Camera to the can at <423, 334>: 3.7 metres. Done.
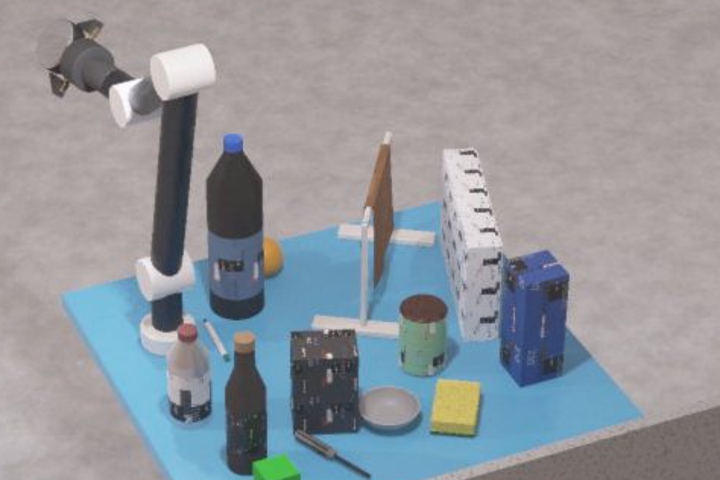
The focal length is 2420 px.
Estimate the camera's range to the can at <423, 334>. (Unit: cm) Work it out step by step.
Distance from the camera ~ 370.0 cm (as stated)
No estimate is needed, so the answer is 370.0 cm.
